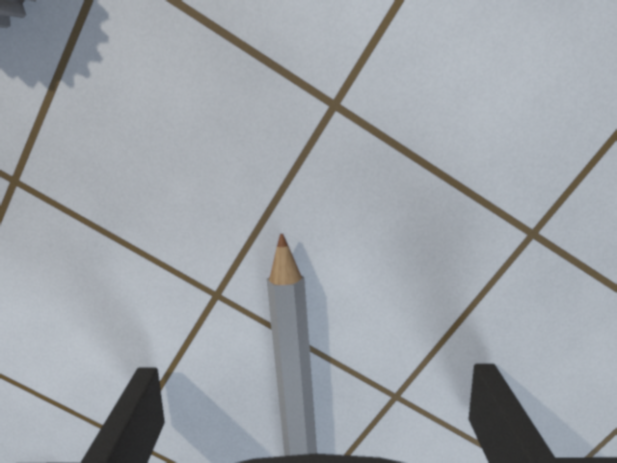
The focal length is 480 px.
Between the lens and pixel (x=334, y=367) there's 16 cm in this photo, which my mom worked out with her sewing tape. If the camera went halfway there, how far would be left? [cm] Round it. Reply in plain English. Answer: That comes to 8 cm.
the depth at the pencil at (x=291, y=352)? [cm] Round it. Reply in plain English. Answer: It's 15 cm away.
